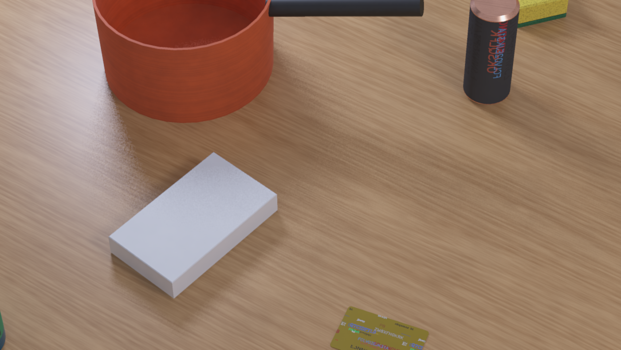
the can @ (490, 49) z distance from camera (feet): 5.9
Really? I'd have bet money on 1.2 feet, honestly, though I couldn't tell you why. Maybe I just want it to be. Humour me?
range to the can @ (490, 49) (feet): 5.9
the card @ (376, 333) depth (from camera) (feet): 5.4
